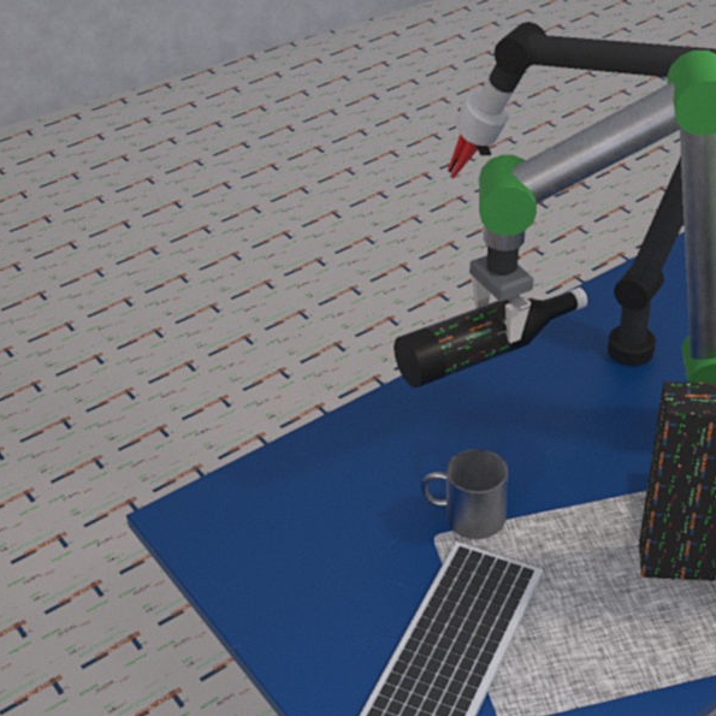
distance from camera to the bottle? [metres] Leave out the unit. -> 1.73
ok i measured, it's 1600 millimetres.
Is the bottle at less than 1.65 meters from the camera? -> yes
